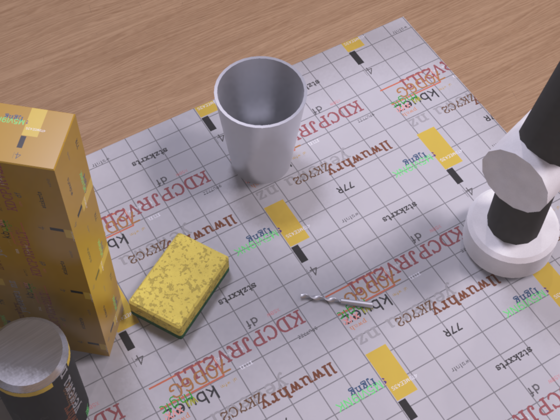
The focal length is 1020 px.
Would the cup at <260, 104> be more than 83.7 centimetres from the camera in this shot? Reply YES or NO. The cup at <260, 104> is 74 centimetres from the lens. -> NO
